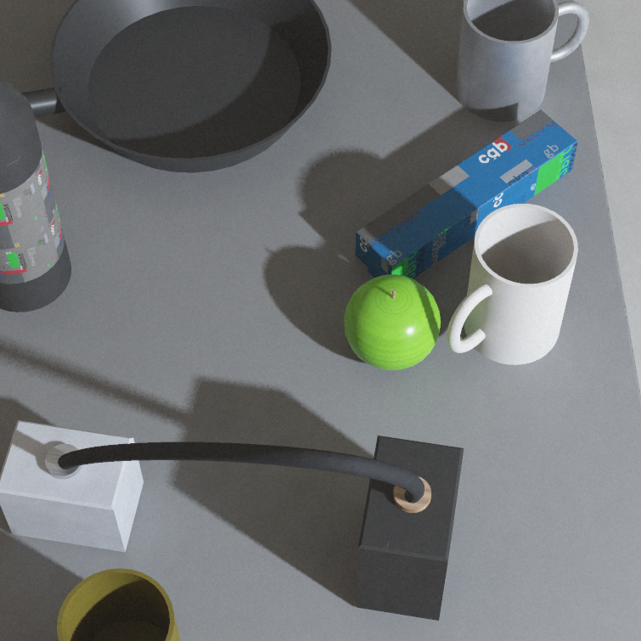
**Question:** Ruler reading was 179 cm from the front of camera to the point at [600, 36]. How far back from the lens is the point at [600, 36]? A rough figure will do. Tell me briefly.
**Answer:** You said it's 179 cm.

